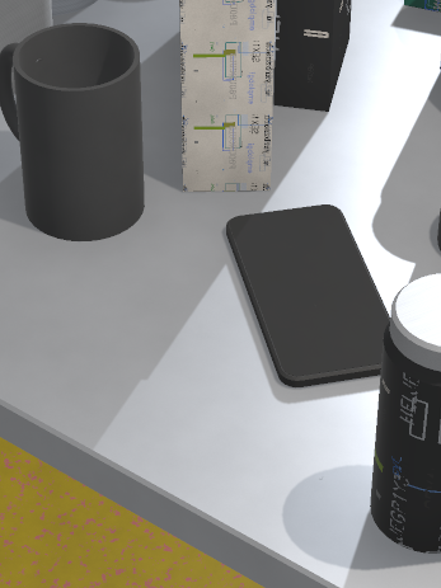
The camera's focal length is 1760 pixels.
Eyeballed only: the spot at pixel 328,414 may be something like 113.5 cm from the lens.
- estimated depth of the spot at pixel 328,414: 94.8 cm
